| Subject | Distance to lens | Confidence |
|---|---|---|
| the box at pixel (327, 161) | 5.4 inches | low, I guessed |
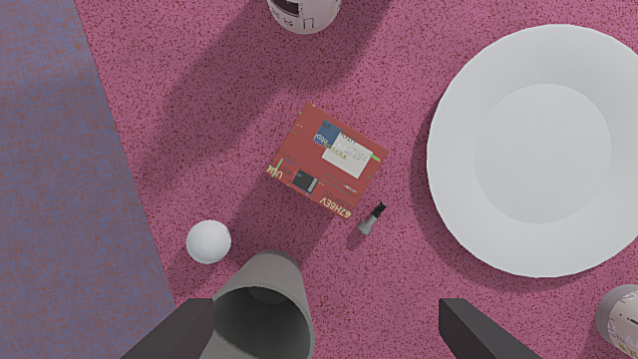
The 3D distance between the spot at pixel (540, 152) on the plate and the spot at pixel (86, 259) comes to 48.6 inches.
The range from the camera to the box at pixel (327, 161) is 10.6 inches.
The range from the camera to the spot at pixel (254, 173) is 13.1 inches.
